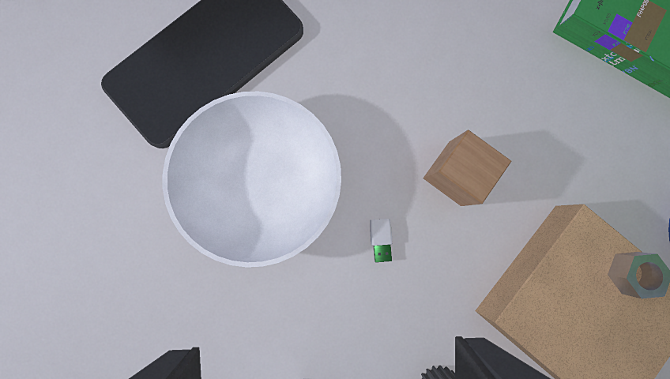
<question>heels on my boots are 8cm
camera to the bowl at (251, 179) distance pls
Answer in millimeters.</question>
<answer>About 235 mm</answer>
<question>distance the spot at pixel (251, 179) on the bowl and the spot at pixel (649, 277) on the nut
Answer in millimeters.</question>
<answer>About 268 mm</answer>
